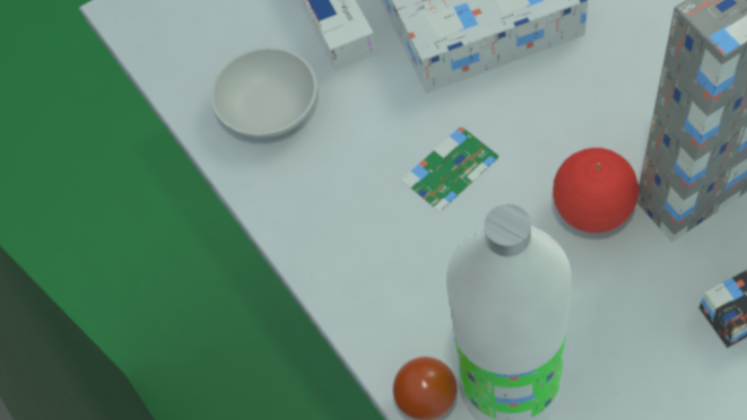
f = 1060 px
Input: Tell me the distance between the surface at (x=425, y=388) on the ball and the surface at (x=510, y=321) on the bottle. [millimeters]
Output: approx. 203 millimetres
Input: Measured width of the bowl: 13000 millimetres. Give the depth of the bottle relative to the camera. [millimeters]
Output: approx. 720 millimetres
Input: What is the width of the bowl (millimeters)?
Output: That 13000 millimetres doesn't fit this picture. I'd estimate 104 millimetres.
